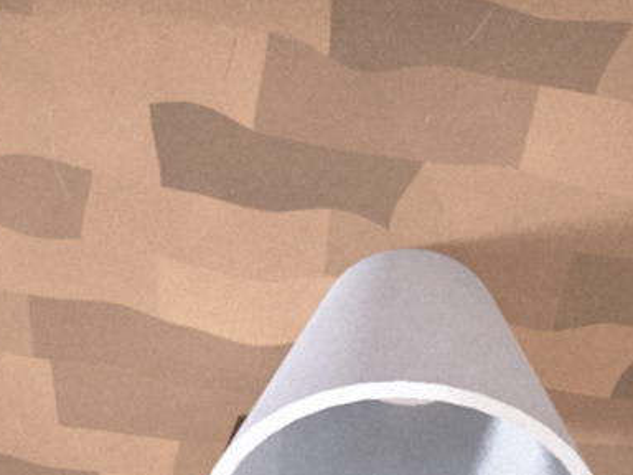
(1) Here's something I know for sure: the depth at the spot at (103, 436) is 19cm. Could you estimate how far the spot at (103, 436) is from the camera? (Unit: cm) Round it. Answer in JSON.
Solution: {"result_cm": 19}
